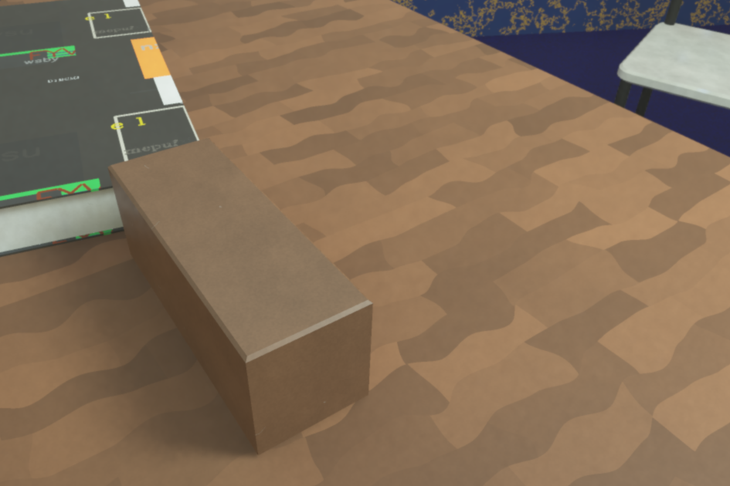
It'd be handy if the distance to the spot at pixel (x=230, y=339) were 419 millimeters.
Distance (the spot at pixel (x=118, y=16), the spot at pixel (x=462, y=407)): 344 millimeters
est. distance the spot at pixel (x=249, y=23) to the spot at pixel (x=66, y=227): 263 millimeters
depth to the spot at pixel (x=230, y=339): 172 millimeters
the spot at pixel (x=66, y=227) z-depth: 268 millimeters
